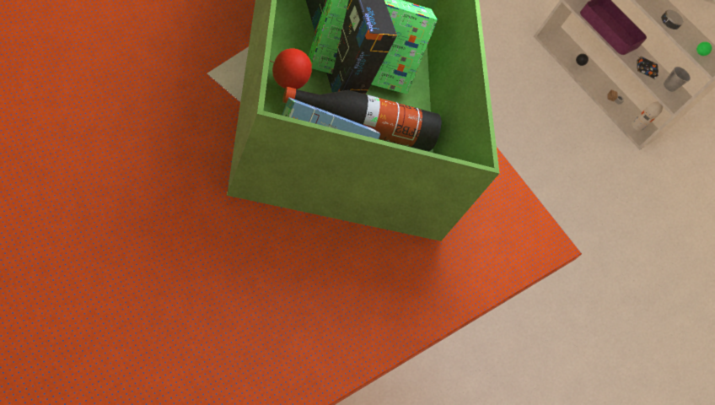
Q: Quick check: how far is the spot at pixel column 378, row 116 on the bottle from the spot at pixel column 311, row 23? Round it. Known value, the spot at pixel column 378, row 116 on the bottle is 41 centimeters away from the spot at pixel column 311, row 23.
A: 41 centimeters
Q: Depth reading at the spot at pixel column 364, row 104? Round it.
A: approximately 179 centimeters
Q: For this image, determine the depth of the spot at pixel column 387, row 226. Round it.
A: approximately 172 centimeters
